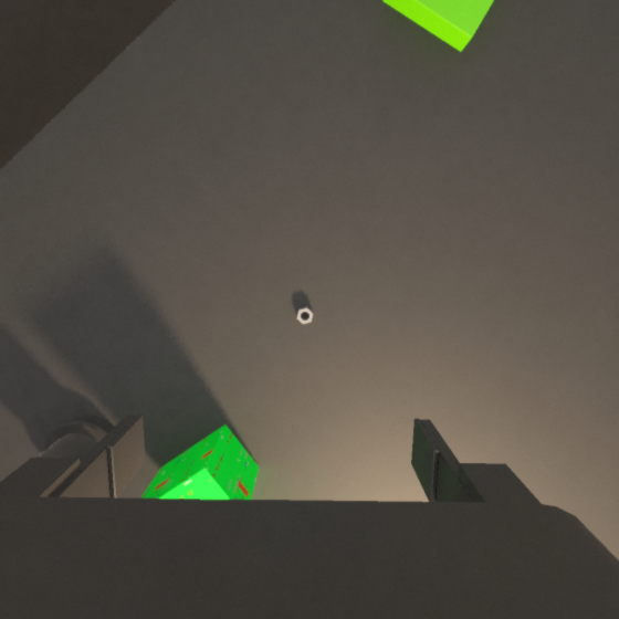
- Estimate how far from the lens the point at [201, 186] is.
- 0.42 meters
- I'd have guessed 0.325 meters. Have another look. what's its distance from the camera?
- 0.42 meters
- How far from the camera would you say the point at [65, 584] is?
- 0.068 meters
